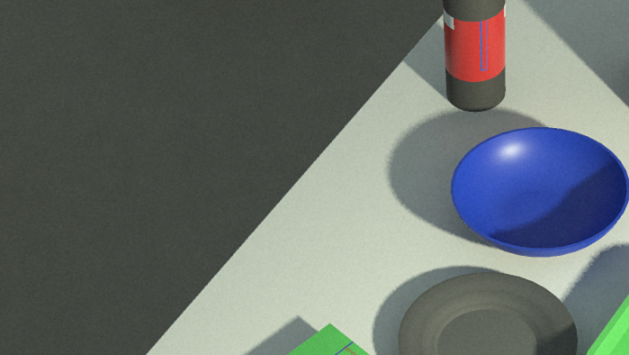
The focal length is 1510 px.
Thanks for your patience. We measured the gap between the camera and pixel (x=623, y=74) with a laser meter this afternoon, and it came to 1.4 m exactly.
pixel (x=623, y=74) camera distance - 1.4 m.
